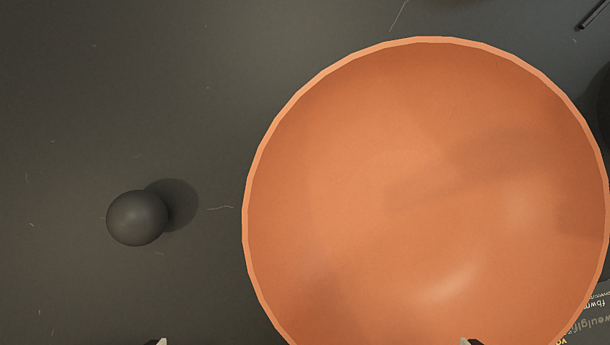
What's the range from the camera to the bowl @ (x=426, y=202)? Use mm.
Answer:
232
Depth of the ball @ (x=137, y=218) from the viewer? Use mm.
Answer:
203
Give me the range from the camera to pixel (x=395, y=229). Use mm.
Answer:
234
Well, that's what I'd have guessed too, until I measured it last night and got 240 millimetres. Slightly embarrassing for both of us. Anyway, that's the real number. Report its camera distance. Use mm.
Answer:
240
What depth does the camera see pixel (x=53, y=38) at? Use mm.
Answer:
232
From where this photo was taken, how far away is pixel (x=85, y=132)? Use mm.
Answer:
237
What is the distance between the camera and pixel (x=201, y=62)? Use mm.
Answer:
234
